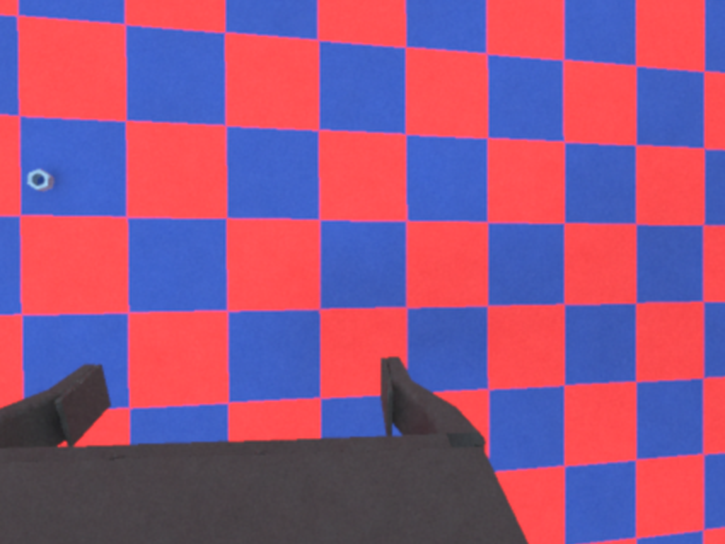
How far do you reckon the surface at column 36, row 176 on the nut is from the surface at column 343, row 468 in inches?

~9.2 inches

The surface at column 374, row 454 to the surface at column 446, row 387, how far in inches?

~6.7 inches

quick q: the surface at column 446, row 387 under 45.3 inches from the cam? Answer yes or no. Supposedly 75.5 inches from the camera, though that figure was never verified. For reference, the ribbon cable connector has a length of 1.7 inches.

Yes

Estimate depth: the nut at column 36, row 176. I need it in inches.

~8.4 inches

